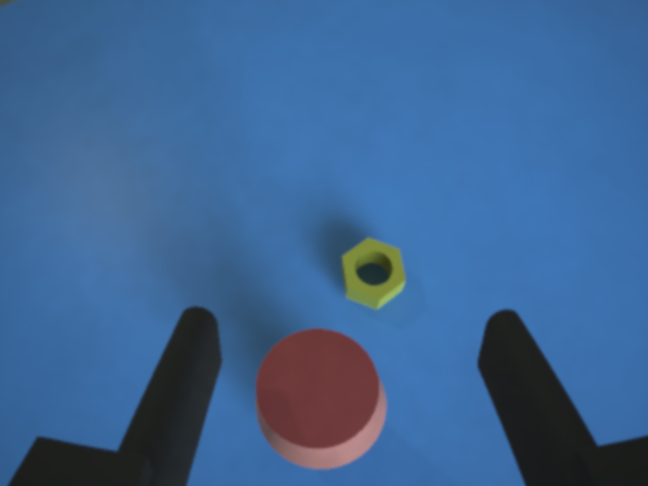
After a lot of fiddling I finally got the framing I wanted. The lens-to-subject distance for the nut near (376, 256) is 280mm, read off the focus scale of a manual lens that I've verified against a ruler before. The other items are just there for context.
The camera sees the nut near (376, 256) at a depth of 280mm.
